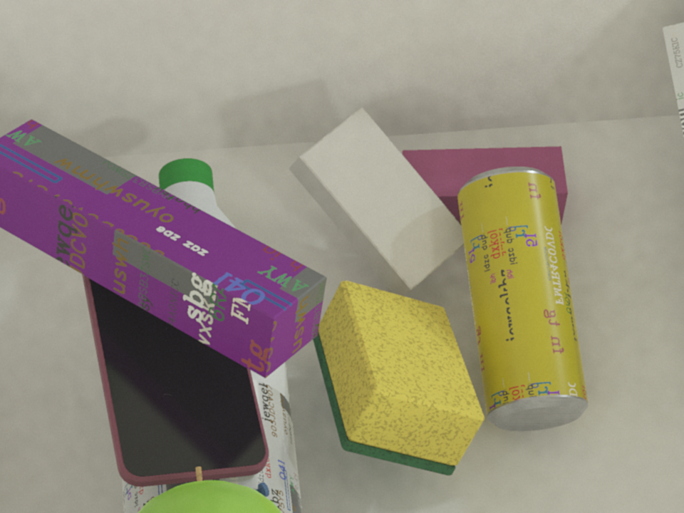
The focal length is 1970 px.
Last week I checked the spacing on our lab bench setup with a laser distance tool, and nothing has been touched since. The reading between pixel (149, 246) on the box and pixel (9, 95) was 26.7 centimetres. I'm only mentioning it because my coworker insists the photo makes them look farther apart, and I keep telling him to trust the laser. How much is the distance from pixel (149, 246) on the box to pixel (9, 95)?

26.7 centimetres

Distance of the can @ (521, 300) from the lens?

~128.6 centimetres

